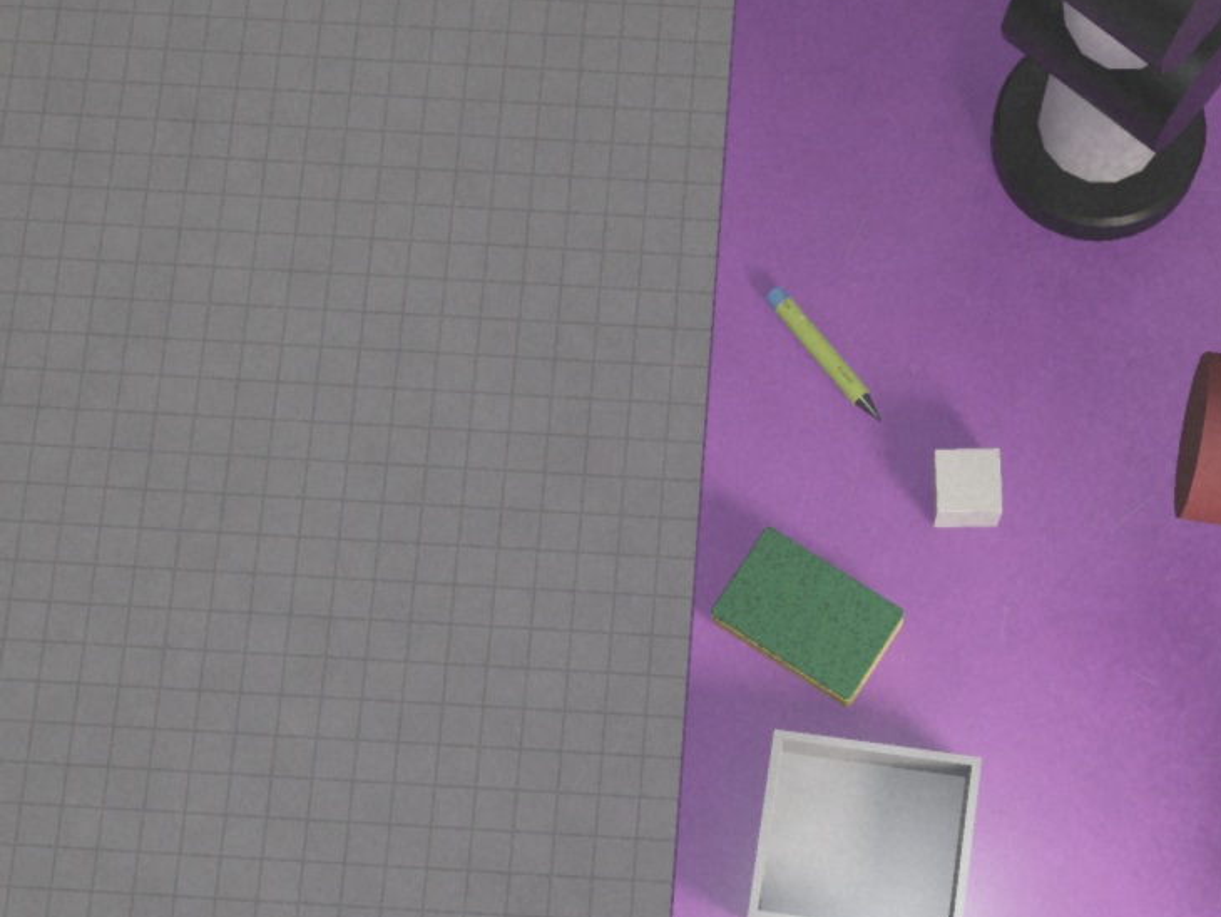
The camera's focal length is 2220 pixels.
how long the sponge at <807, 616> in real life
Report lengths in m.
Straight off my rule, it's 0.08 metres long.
0.08

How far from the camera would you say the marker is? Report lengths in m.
1.11

